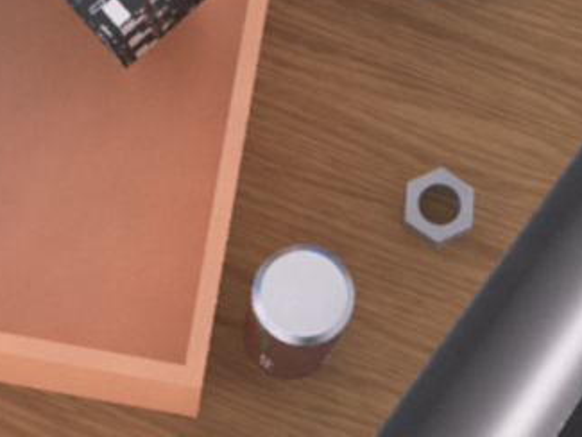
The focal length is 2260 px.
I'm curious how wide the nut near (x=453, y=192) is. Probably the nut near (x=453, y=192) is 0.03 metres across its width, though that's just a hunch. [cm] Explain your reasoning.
Depth ~ 130.2 cm
Endpoints: (405, 186), (467, 228)
Size in the image = sqrt((467 - 405)**2 + (228 - 186)**2) = 75 px
Actual size = depth * size in the image / focal length = 130.2 * 75 / 2260 = 4.3 cm
